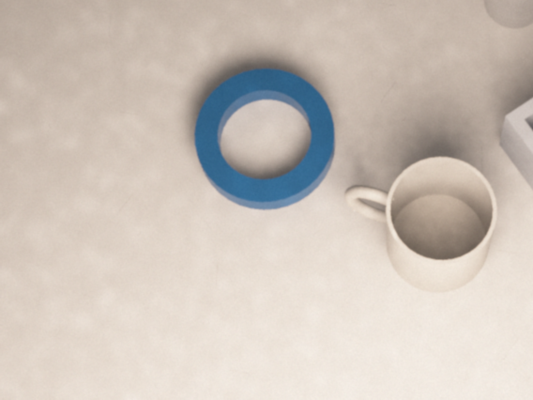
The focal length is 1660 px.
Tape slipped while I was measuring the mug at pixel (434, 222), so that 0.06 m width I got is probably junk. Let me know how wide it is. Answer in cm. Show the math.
Depth ≈ 127.6 cm
Edge pixels: (386, 250), (485, 179)
Apparent span = √((485 − 386)² + (250 − 179)²) = 122 px
Actual span = depth × apparent span ÷ focal length = 127.6 × 122 ÷ 1660 = 9.4 cm
